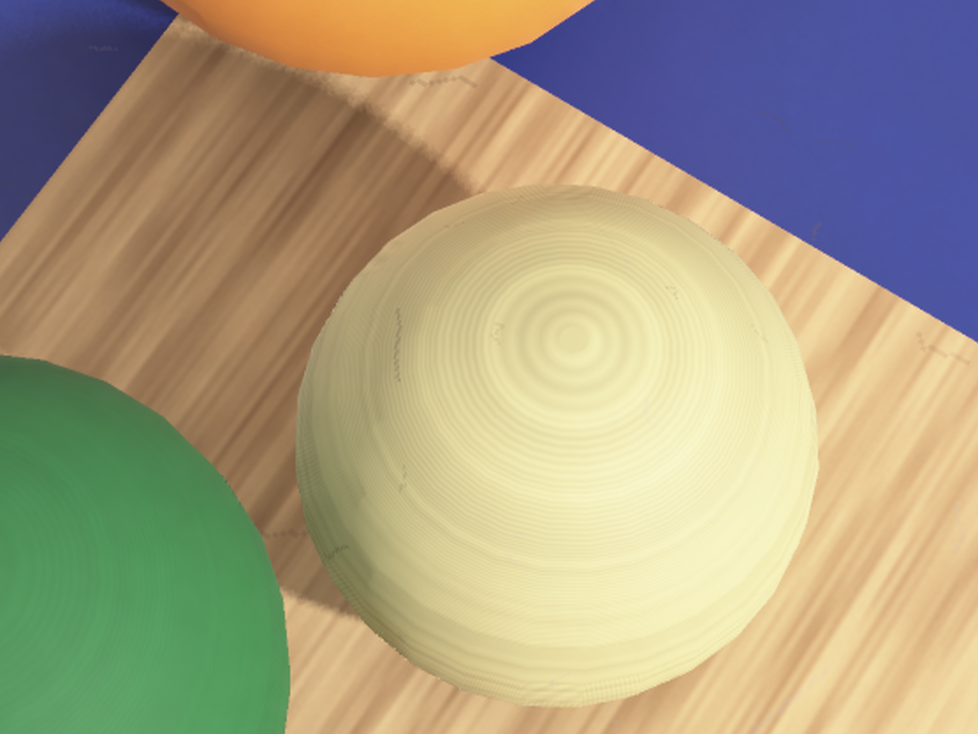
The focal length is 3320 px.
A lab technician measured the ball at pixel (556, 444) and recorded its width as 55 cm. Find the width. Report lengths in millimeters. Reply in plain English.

That 55 cm doesn't fit this picture. I'd estimate 55 millimeters.

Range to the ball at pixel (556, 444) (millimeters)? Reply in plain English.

I'd estimate 332 millimeters.

